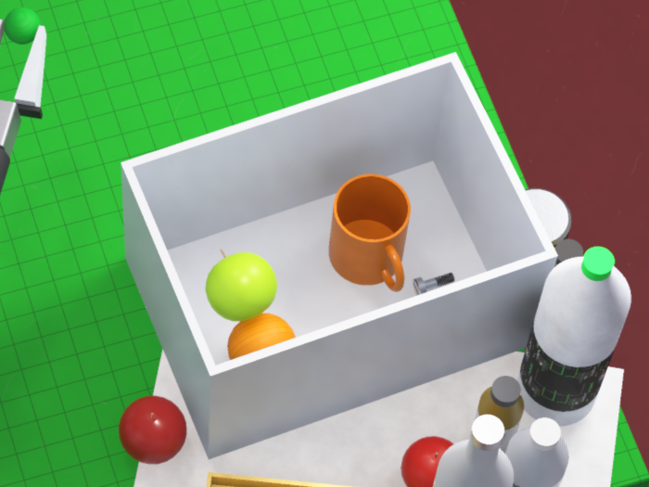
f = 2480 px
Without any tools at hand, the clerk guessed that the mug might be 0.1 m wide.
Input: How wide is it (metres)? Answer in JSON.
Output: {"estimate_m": 0.08}
